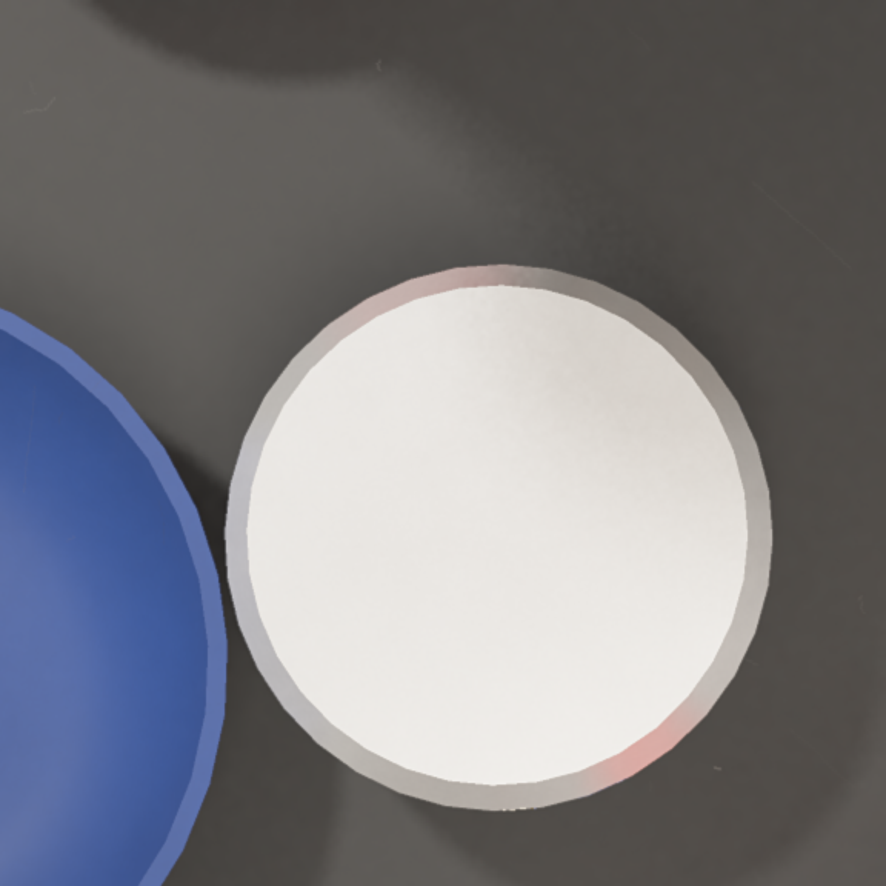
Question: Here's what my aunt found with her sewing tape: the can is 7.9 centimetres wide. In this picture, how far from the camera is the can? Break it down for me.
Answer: Actual size = 7.9 cm (given)
Opposite edges: (306, 730), (691, 345)
Size in pixels = √((691 - 306)² + (730 - 345)²) = 544 px
Focal length ≈ 2490 px
Depth = focal length × actual size / size in pixels = 2490 × 7.9 / 544 = 36.2 cm
